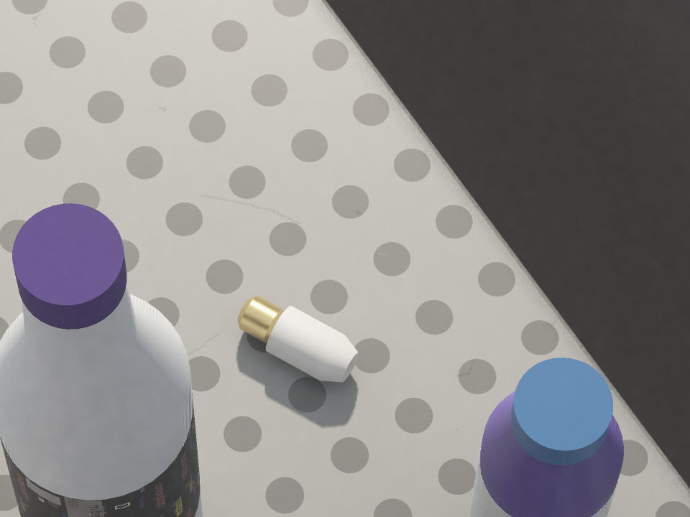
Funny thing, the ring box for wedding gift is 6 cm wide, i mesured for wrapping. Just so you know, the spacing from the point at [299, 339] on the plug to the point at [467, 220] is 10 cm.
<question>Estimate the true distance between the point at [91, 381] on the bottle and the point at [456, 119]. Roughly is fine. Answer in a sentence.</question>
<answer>The segment joining the point at [91, 381] on the bottle and the point at [456, 119] has a length of 71 cm.</answer>
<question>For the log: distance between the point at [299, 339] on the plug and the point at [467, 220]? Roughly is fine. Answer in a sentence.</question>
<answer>As the crow flies, the point at [299, 339] on the plug to the point at [467, 220] is 10 cm.</answer>
